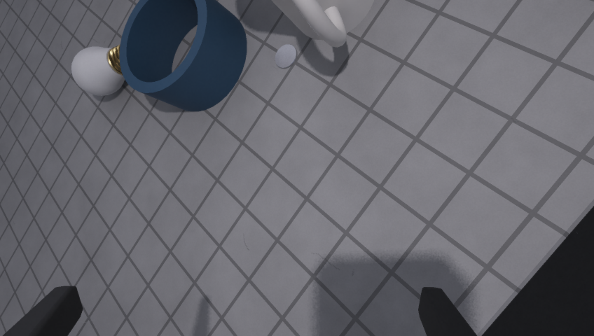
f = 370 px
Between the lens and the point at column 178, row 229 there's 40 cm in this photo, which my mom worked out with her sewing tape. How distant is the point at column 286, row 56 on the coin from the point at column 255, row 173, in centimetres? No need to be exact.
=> 12
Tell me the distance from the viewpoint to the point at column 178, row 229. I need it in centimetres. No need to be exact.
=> 40
